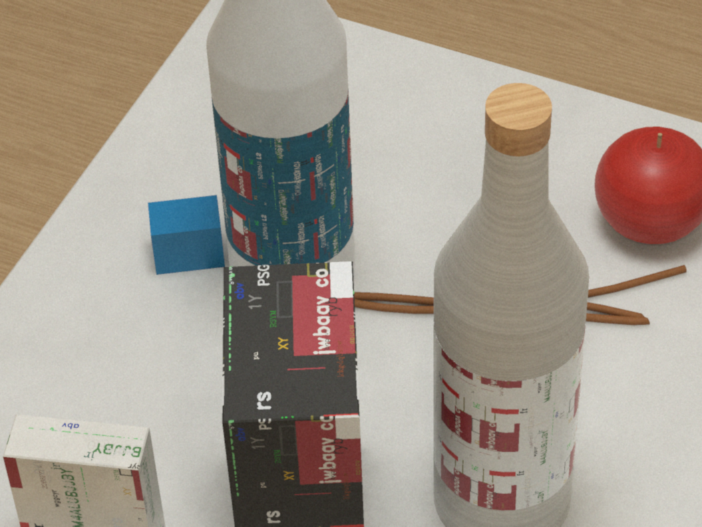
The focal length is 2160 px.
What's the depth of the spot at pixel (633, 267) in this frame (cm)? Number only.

130.3

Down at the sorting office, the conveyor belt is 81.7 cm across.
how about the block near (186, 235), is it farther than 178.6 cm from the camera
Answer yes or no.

no

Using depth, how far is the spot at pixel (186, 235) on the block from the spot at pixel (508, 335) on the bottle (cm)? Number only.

31.3

